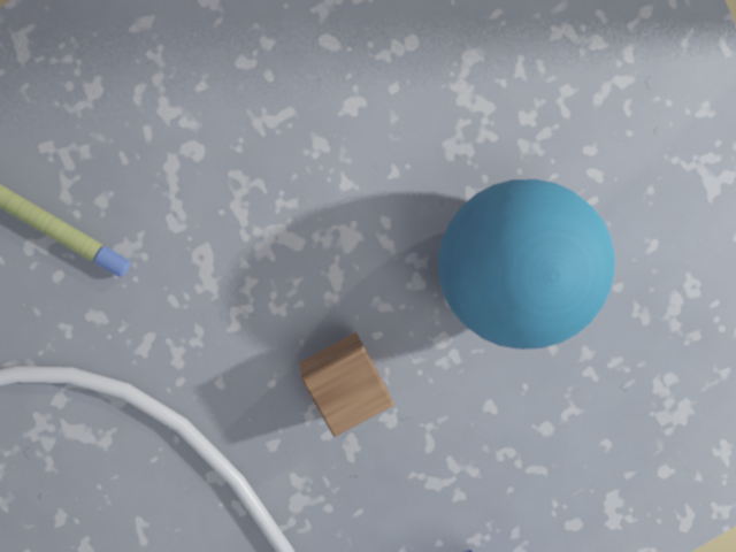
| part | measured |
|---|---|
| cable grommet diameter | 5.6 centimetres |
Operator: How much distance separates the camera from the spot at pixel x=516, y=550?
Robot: 28.7 centimetres
